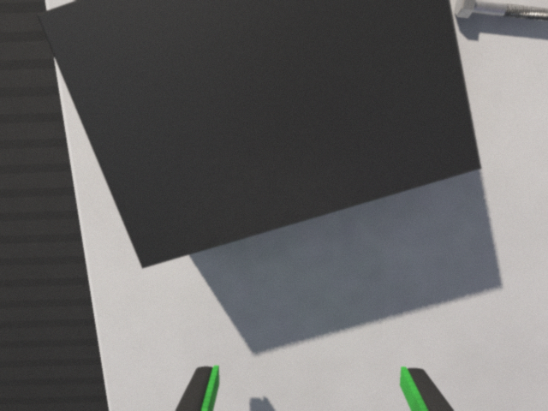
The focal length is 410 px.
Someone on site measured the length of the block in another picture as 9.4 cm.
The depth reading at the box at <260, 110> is 10.7 cm.
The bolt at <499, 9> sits 13.2 cm from the camera.
